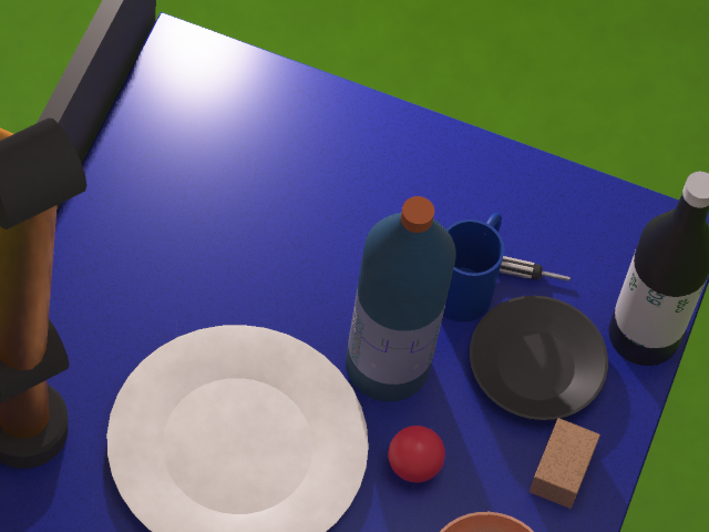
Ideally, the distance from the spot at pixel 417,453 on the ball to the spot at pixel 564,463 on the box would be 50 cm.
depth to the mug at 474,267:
265 cm.
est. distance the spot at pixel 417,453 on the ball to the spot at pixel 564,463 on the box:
15 cm.
